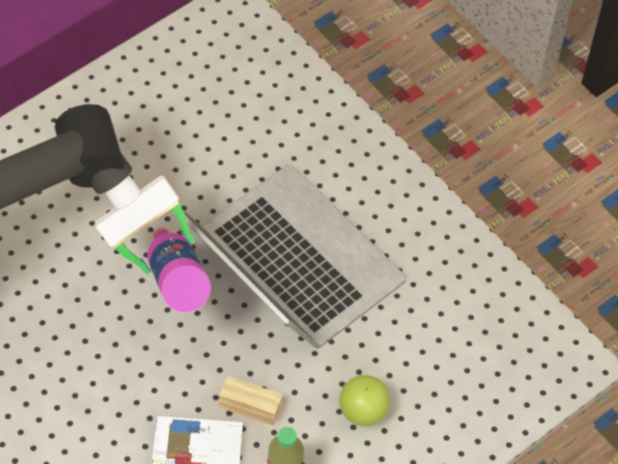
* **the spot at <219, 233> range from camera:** 11 feet.
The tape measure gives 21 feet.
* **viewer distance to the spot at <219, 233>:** 21 feet.
